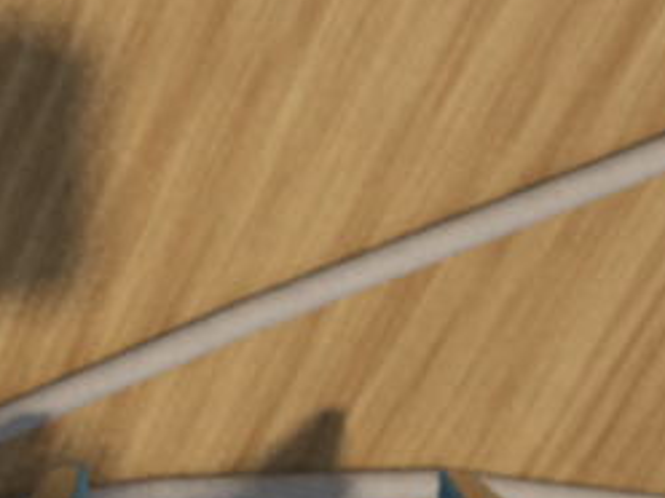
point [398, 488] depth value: 16.1 centimeters
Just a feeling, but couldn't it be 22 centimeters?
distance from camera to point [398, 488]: 16.1 centimeters
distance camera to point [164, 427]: 15.8 centimeters
